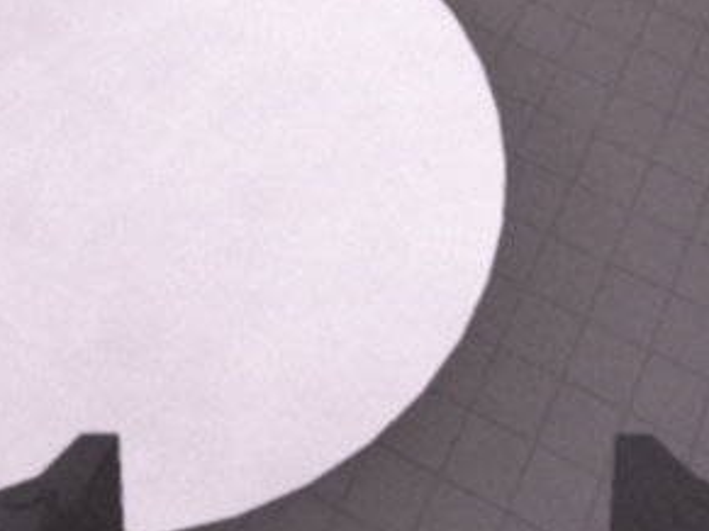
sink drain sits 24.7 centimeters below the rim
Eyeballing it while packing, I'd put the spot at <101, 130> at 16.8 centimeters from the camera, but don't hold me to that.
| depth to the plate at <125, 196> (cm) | 22.5 |
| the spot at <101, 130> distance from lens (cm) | 23.2 |
